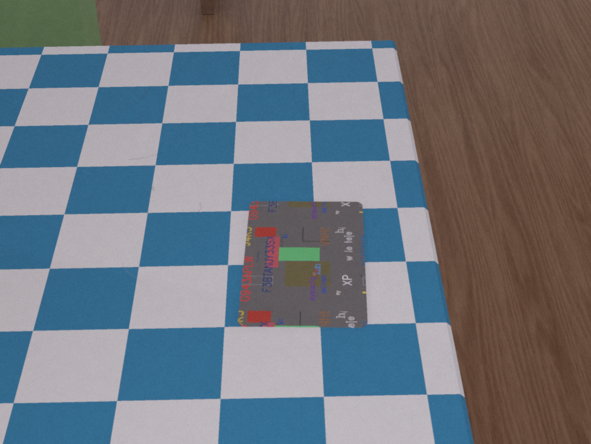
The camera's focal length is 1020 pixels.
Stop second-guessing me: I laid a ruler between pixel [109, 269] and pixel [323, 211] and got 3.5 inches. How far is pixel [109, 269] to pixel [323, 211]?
It comes to 3.5 inches.
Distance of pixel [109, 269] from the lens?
It's 15.2 inches away.
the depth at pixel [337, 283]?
That's 14.8 inches.
